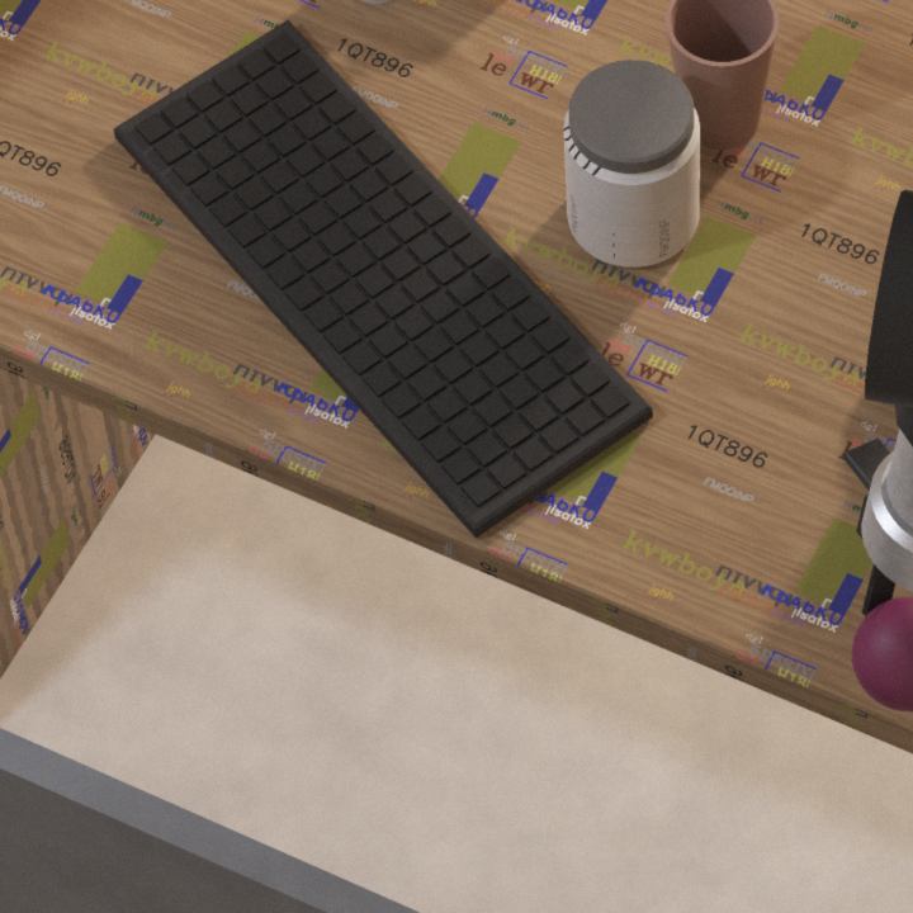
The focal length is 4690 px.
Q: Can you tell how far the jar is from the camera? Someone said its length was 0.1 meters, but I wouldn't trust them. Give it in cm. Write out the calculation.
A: Real size ≈ 12.8 cm
Edge pixels: (632, 60), (632, 266)
Apparent size = 266 - 60 = 206 px
Depth = focal length · real size / apparent size = 4690 · 12.8 / 206 = 291.4 cm
